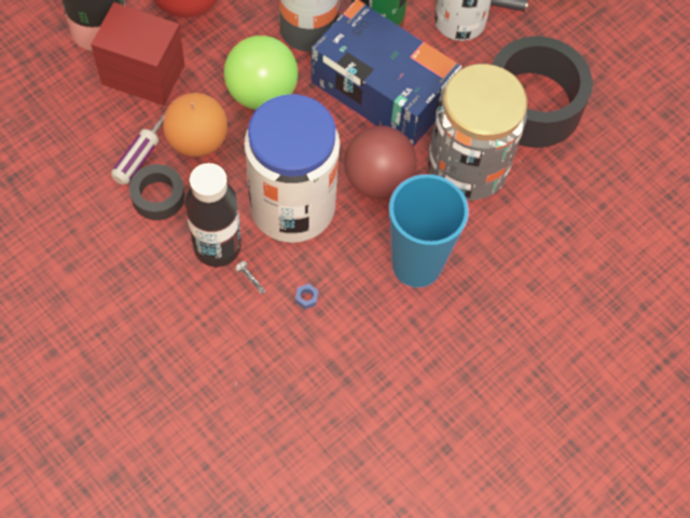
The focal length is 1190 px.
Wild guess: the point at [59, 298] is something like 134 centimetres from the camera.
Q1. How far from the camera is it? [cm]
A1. 109.2

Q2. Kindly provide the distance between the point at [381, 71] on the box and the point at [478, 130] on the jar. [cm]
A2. 14.2

